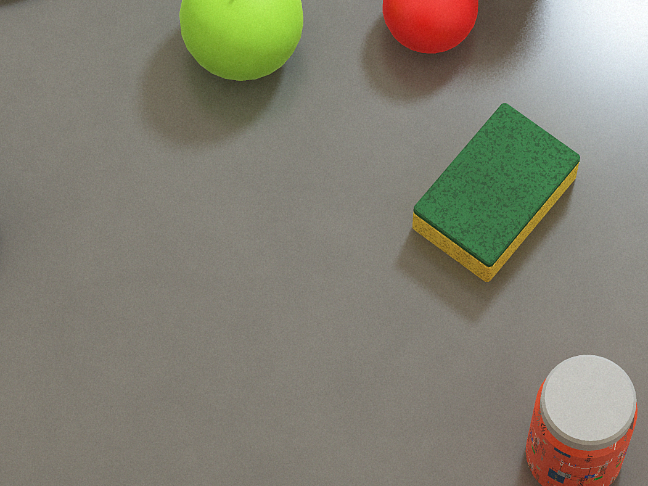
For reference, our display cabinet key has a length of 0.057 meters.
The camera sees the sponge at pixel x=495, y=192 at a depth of 1.72 meters.
